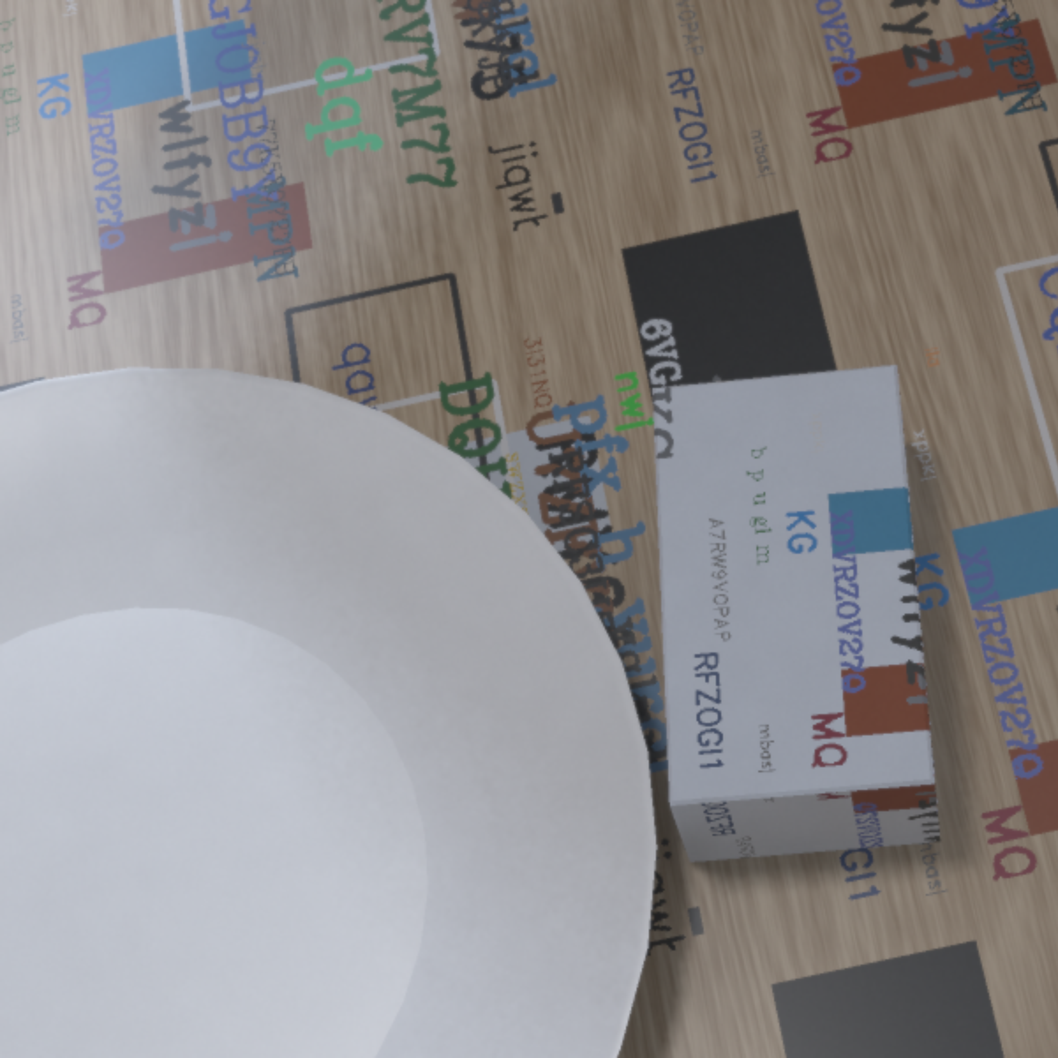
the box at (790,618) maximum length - 4.2 inches.
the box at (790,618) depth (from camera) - 22.5 inches.
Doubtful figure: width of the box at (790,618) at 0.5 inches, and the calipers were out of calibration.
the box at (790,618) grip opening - 2.2 inches.
